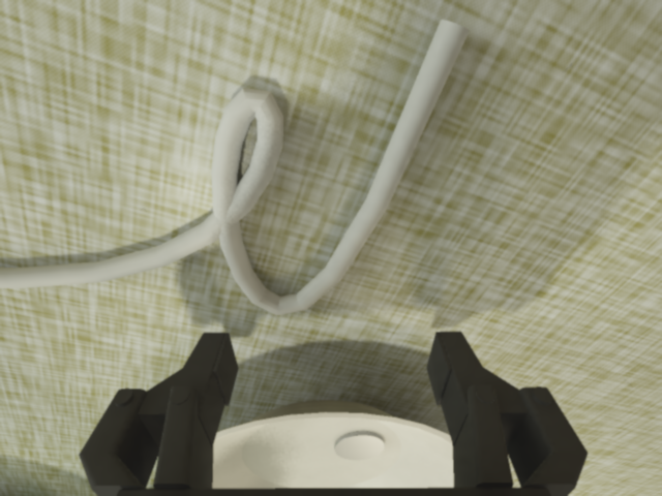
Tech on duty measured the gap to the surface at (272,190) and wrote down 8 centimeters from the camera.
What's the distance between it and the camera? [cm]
8 cm

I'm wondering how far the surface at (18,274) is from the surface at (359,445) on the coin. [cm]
13.3 cm

